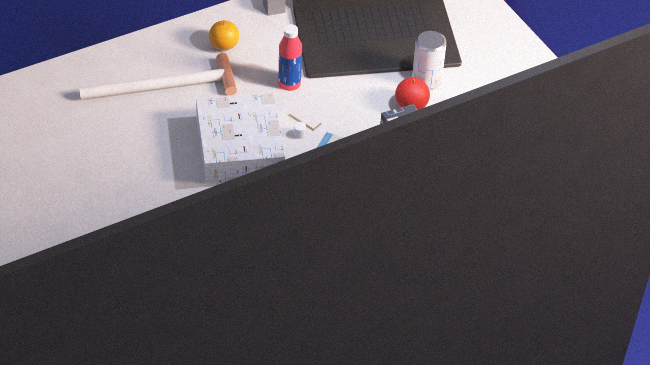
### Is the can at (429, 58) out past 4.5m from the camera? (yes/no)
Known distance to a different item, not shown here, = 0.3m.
no

